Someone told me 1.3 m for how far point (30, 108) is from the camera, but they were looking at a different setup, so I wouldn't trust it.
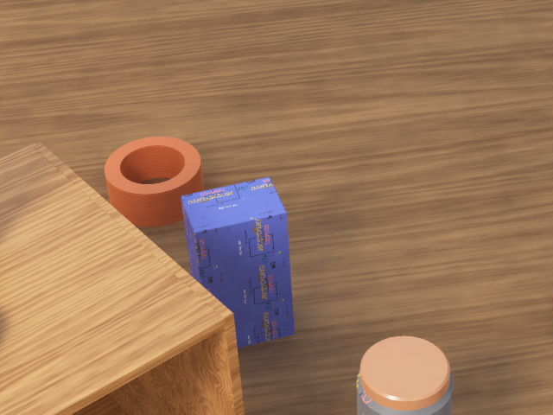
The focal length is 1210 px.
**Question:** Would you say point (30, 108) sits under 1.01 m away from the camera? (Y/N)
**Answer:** N.

